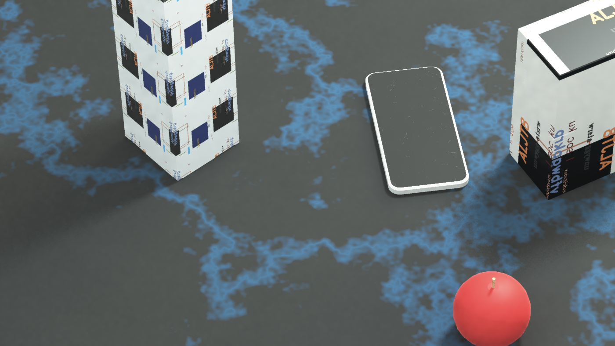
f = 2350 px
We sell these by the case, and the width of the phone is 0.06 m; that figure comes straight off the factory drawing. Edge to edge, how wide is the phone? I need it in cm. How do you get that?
True span = 6.0 cm (given)
There's nothing to calculate: the width is 6.0 cm.
